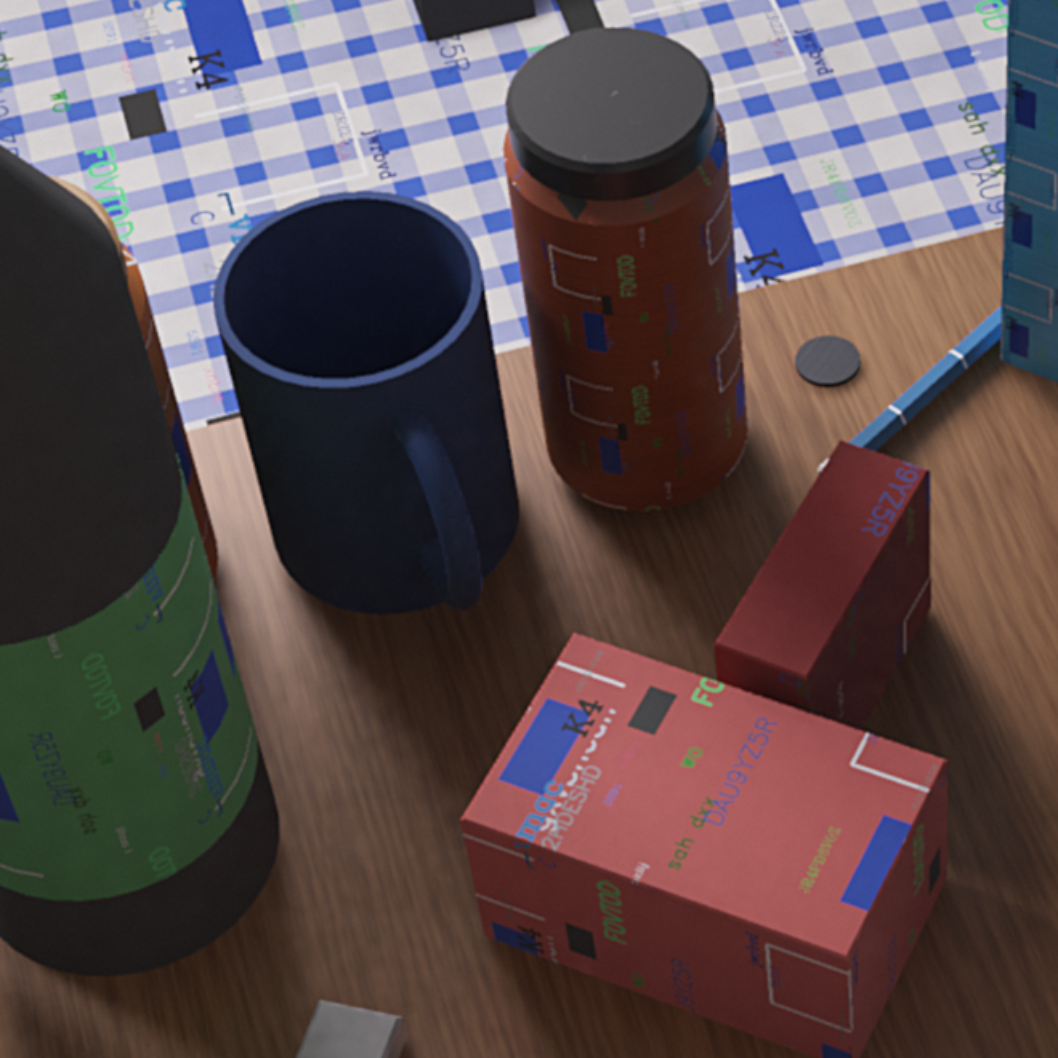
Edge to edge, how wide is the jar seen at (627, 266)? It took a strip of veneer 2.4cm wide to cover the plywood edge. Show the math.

Depth ≈ 94.6 cm
Edge pixels: (521, 277), (735, 259)
Size in pixels = sqrt((735 - 521)^2 + (277 - 259)^2) = 215 px
Focal length ≈ 3250 px
Actual size = depth * size in pixels / focal length = 94.6 * 215 / 3250 = 6.3 cm
